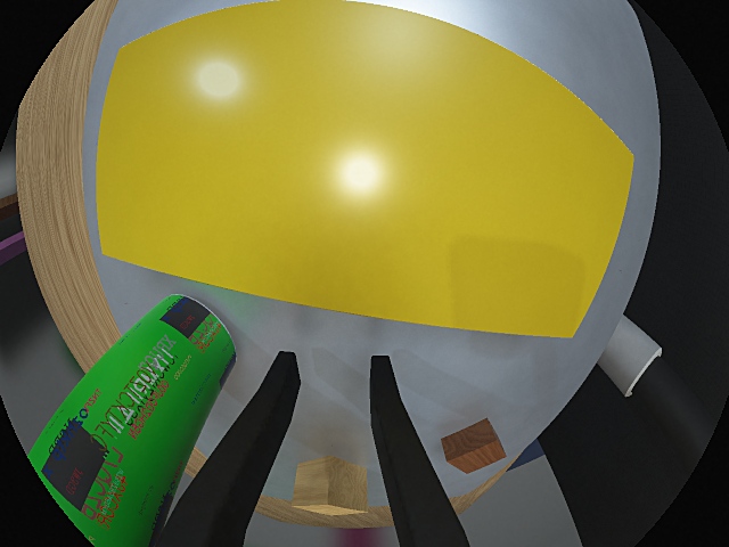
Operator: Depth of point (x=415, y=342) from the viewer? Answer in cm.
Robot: The camera is 10.8 centimetres from point (x=415, y=342).
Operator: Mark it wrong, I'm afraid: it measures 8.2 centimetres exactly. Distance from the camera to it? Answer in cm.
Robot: Using the given value, 8.2 centimetres.
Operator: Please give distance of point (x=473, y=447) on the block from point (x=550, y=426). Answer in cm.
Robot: Straight line: 59.4 centimetres.
